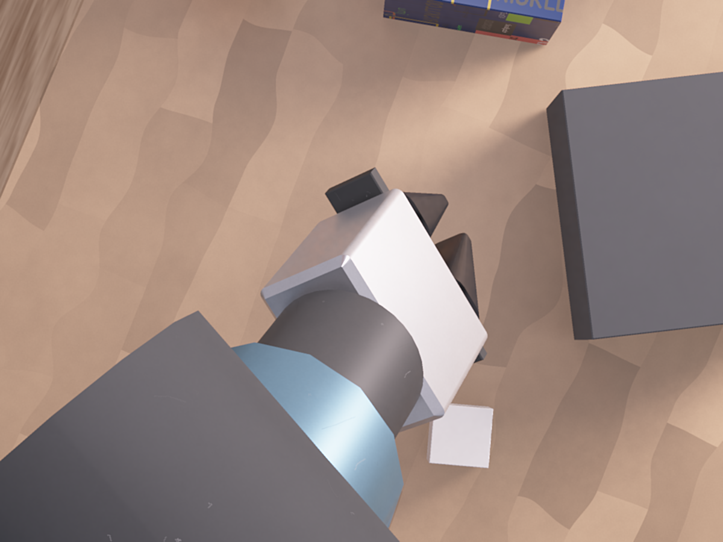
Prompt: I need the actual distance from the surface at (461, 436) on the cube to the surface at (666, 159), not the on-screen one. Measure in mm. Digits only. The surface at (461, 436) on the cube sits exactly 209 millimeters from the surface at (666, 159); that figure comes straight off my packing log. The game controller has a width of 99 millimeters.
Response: 209

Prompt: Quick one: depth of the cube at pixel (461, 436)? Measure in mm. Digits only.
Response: 953

